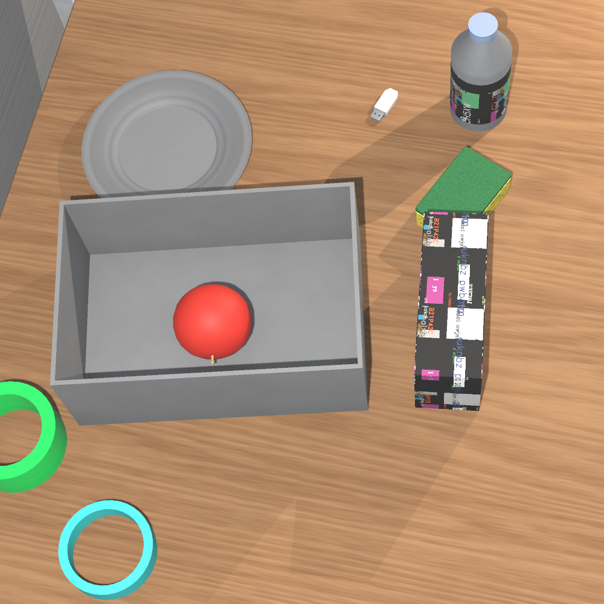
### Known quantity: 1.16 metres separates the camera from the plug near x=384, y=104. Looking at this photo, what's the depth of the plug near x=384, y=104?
1.16 metres

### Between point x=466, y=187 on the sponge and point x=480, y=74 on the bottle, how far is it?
around 0.09 metres

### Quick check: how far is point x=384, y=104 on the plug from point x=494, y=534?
around 0.38 metres

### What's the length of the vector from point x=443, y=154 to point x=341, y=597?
around 0.38 metres

